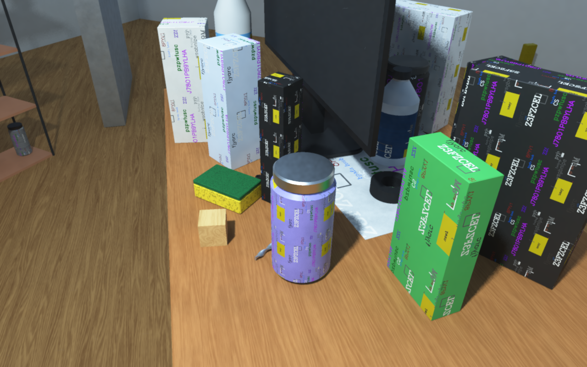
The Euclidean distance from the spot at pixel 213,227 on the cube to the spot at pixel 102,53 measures 1922 millimetres.
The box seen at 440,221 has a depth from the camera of 428 millimetres.
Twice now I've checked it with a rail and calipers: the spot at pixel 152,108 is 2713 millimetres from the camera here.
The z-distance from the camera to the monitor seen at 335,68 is 682 millimetres.
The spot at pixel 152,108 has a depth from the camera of 2713 millimetres.
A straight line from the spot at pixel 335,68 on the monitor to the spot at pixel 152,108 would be 2255 millimetres long.
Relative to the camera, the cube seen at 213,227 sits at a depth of 591 millimetres.
